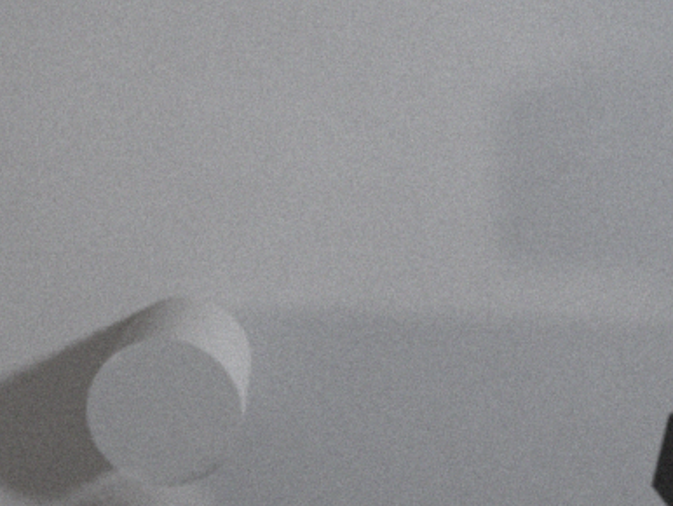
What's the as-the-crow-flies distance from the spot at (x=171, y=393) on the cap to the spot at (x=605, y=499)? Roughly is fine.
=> 11 centimetres
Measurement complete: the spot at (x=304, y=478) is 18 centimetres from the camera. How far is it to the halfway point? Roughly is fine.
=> 9 centimetres
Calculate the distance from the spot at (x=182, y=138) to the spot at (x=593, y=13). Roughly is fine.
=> 9 centimetres
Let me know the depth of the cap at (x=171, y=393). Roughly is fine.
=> 14 centimetres
